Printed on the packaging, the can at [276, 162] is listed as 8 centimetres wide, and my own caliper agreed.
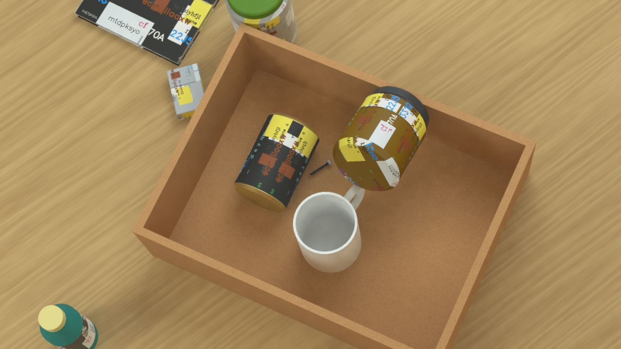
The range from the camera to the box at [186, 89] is 186 centimetres.
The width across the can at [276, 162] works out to 8 centimetres.
